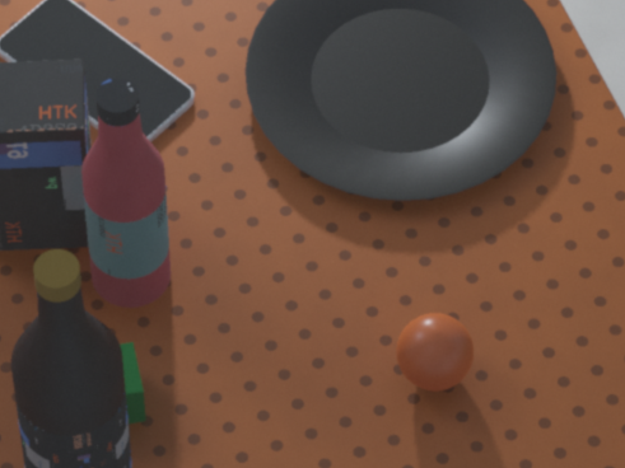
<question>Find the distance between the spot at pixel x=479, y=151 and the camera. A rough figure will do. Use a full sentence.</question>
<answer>The camera is separated from the spot at pixel x=479, y=151 by 9 ft.</answer>
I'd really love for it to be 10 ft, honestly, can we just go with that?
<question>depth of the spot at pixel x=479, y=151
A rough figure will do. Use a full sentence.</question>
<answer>Seen from the camera, the spot at pixel x=479, y=151 lies at a depth of 9 ft.</answer>
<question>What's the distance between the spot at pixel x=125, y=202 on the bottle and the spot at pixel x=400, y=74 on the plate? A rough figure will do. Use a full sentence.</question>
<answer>The spot at pixel x=125, y=202 on the bottle and the spot at pixel x=400, y=74 on the plate are 1 ft apart.</answer>
